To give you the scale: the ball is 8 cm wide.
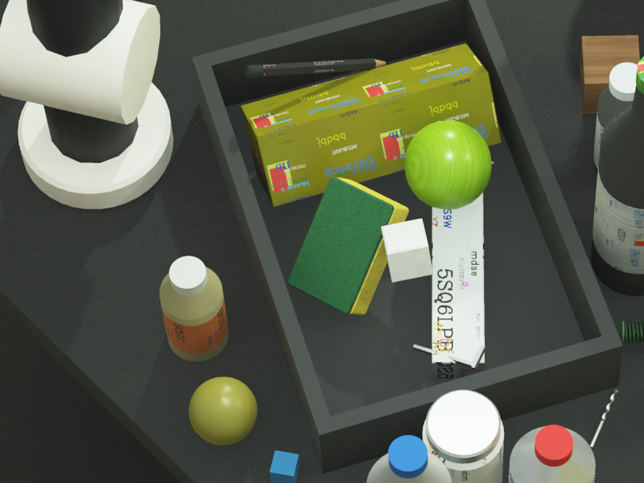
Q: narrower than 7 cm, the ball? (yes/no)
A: no
